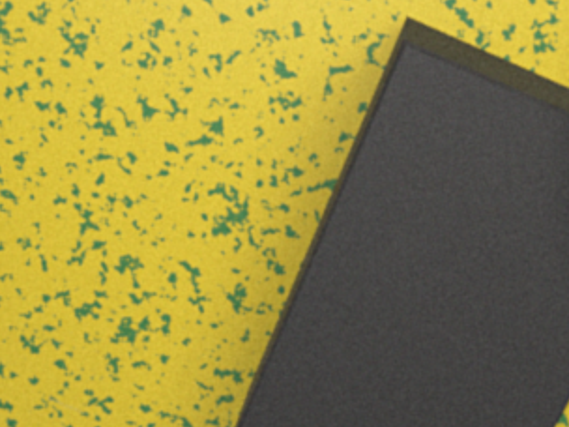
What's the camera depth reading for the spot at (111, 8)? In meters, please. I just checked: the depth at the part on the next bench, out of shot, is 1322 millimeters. approximately 0.232m
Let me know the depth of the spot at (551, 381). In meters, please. approximately 0.2m
